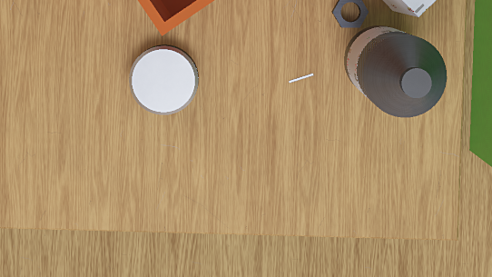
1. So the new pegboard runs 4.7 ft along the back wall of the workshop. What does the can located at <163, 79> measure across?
0.3 ft, roughly.
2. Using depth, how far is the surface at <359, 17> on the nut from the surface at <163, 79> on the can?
Close to 0.8 ft.
